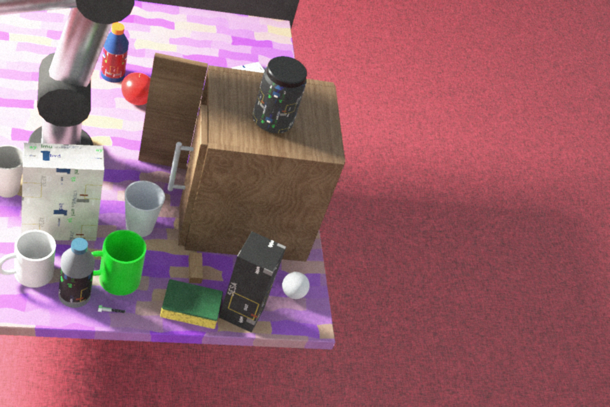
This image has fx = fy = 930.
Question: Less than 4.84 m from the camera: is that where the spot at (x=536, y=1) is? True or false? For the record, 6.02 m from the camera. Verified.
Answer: False.

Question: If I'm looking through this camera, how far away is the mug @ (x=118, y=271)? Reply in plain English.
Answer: The camera sees the mug @ (x=118, y=271) at a depth of 2.52 m.

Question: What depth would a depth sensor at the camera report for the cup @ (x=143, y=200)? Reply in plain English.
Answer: Along the camera's viewing axis, the cup @ (x=143, y=200) is 2.76 m out.

